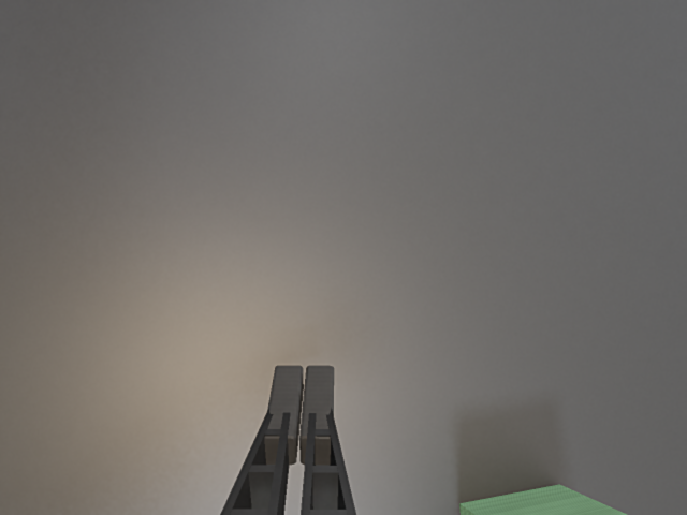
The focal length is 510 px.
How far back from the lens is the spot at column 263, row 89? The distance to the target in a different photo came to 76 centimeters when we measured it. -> Roughly 18.8 centimeters.
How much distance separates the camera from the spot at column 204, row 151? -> Roughly 17.9 centimeters.
